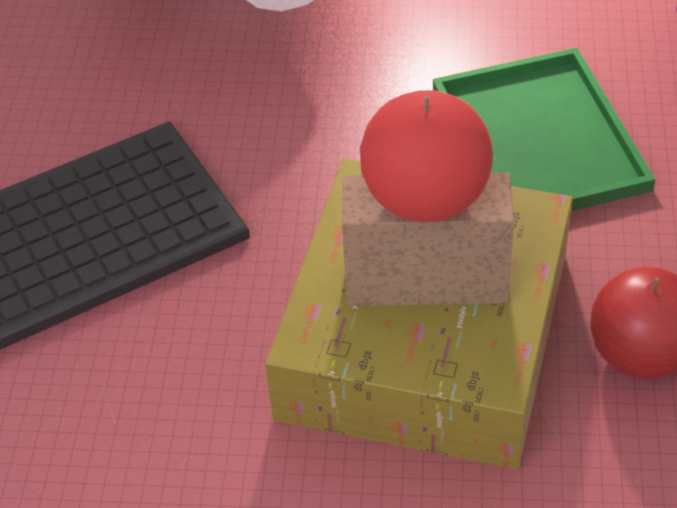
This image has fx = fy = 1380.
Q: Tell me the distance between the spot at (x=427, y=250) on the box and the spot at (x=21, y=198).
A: 33.6 cm
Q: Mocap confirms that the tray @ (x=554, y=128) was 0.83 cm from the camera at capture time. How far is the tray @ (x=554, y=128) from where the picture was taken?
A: 0.83 cm can't be right. It looks like about 105 cm.
